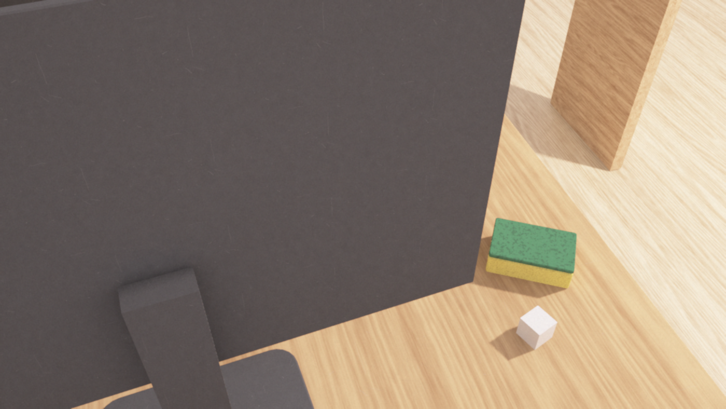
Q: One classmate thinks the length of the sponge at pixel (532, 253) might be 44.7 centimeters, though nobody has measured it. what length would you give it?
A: Approximately 10.5 centimeters.
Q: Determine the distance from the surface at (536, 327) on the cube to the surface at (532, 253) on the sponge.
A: Around 11.1 centimeters.
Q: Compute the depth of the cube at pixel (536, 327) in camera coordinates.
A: Its depth is about 75.6 centimeters.
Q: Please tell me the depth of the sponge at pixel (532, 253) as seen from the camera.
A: Approximately 83.1 centimeters.
